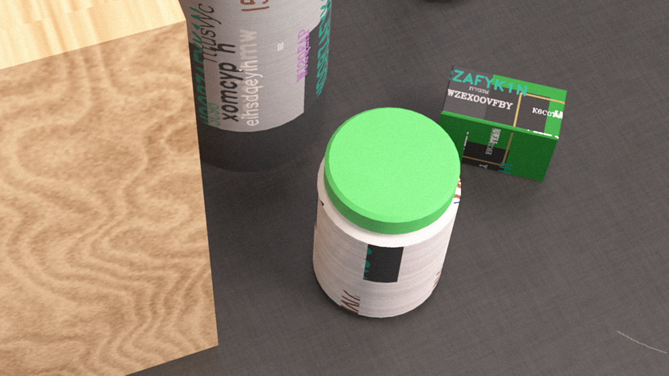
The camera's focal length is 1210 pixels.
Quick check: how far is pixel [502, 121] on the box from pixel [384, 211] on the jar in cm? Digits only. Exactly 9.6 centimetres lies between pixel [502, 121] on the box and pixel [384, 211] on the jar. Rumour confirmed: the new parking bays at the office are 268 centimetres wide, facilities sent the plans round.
9.6
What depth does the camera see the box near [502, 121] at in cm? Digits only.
48.1
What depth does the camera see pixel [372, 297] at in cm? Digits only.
45.1
